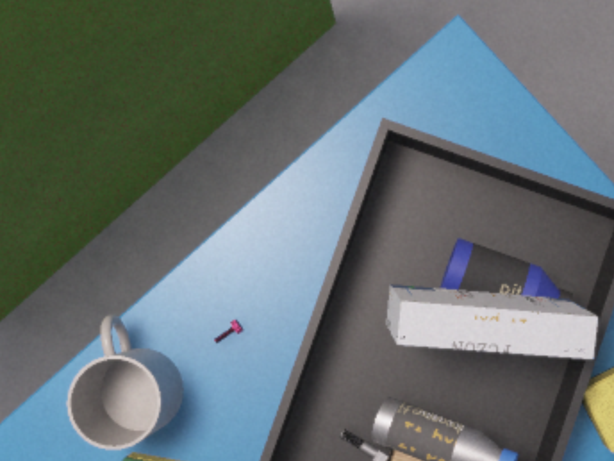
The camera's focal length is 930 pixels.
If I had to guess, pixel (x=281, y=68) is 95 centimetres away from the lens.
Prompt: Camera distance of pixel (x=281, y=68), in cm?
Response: 174.6 centimetres

